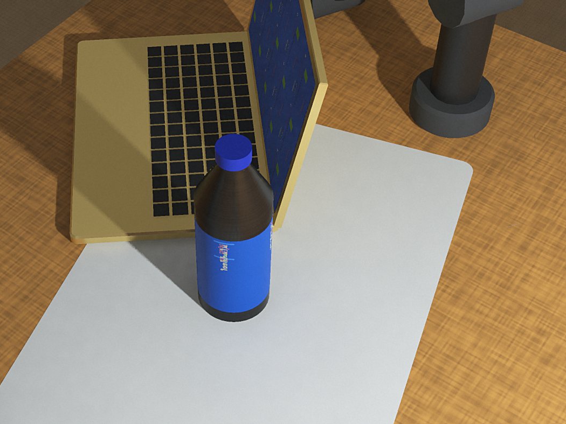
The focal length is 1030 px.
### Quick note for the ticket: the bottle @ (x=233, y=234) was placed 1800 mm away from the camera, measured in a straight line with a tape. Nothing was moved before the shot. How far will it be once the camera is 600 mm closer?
1200 mm

